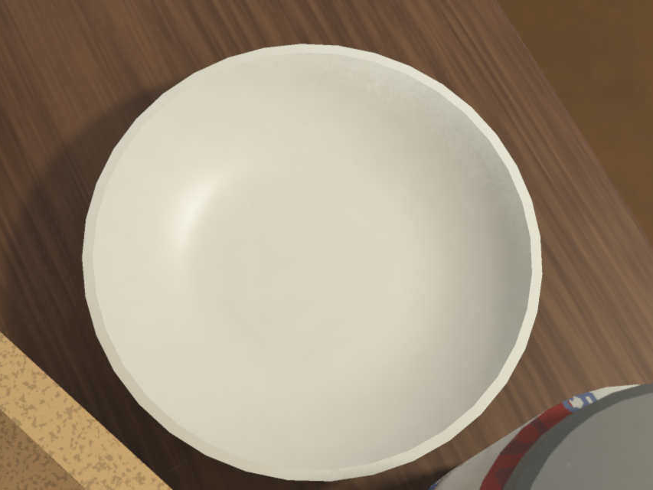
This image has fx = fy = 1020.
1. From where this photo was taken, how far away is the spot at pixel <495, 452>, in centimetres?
20.3
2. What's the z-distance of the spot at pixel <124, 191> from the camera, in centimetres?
30.5
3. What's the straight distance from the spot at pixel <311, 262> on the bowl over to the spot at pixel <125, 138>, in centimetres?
6.9
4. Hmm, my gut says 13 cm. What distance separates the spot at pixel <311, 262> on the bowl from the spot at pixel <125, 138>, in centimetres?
6.9
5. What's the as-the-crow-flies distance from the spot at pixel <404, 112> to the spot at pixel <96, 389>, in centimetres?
12.8
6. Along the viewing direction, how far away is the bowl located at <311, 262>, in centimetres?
32
